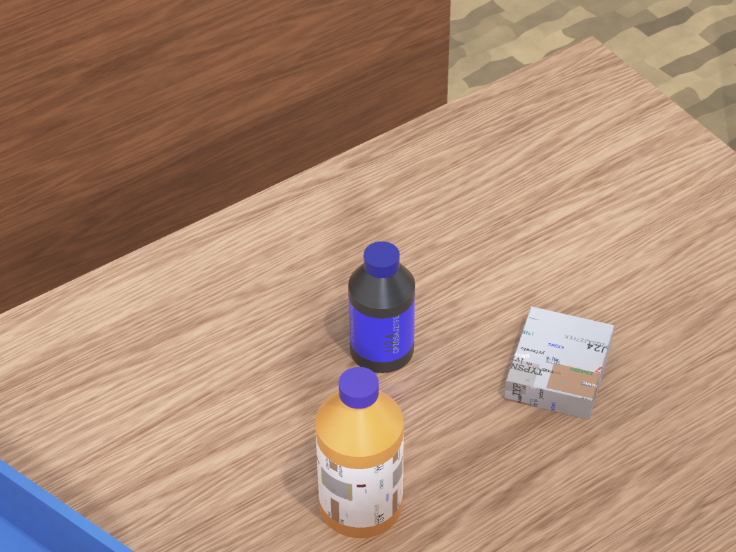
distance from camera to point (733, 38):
3.24 meters
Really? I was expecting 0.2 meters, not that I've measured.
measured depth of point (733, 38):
3.24 meters
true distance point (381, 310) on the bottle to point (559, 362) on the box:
0.16 meters
